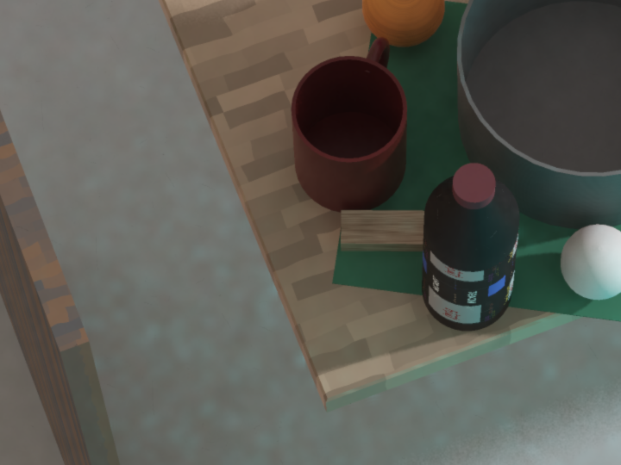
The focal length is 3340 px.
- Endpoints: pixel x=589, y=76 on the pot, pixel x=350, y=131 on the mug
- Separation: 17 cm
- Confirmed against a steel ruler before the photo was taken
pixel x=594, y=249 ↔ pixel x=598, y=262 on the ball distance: 1 cm
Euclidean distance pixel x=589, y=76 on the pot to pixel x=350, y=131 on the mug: 17 cm
